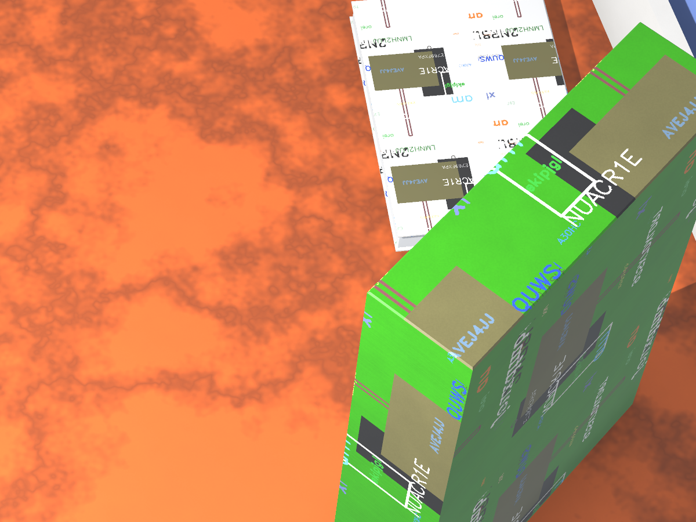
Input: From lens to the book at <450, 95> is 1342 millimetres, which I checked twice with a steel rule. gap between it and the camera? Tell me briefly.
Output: Depth: 1342 millimetres.
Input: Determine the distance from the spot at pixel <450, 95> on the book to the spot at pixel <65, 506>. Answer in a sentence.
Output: It comes to 332 millimetres.
